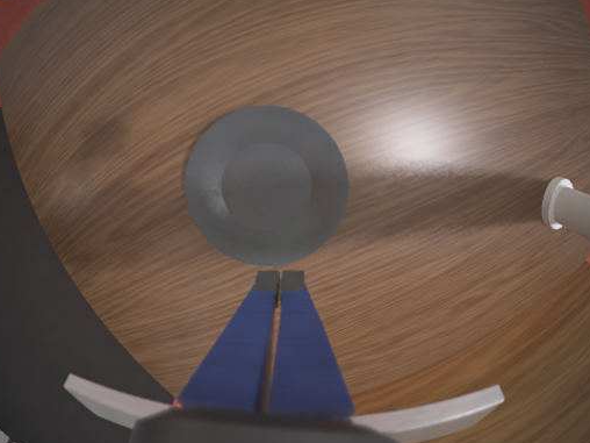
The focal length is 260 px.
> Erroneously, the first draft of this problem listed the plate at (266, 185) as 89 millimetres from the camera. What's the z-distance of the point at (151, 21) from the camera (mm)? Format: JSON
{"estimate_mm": 205}
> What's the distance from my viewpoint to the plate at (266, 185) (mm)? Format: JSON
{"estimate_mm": 272}
